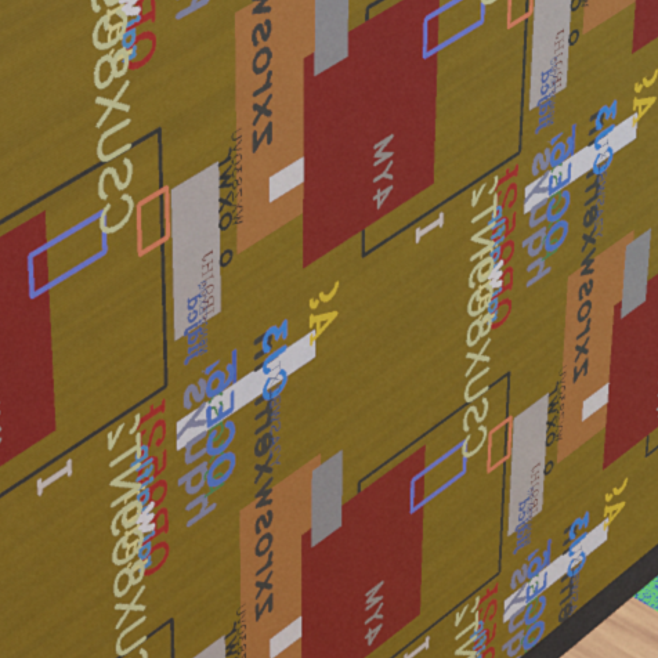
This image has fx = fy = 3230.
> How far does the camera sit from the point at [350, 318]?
60.2 cm
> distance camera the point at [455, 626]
68 cm
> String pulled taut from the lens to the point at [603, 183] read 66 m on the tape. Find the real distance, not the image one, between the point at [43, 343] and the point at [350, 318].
8.9 cm
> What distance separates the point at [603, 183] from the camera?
That 66 m doesn't fit this picture. I'd estimate 66 cm.
